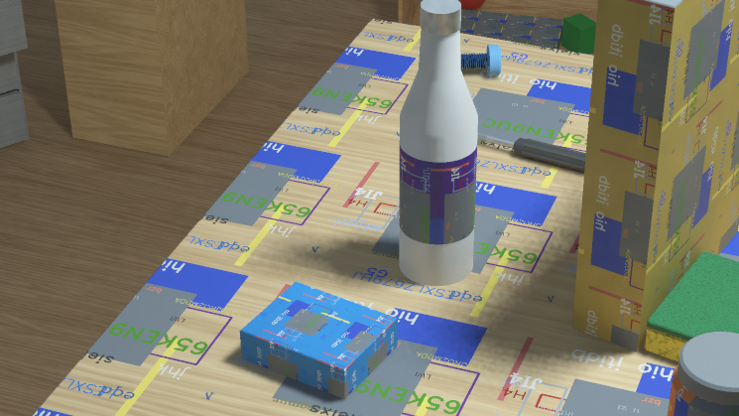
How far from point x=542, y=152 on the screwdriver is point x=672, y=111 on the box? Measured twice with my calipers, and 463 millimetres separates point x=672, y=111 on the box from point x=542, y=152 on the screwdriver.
463 millimetres.
